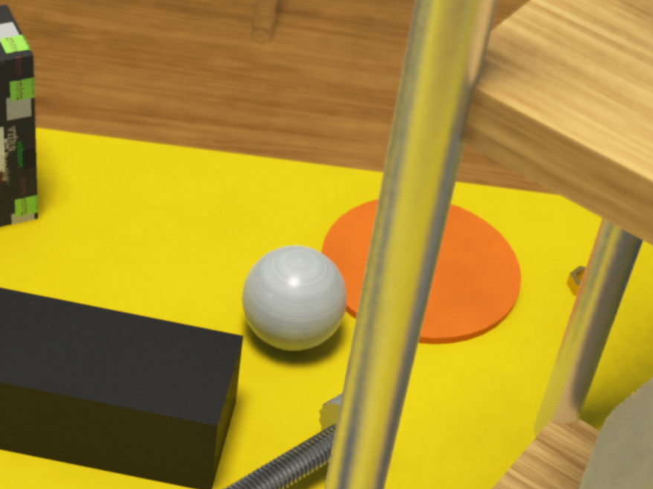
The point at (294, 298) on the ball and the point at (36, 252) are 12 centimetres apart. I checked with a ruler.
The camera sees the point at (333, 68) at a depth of 182.2 centimetres.
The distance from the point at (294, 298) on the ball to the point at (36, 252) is 12 centimetres.
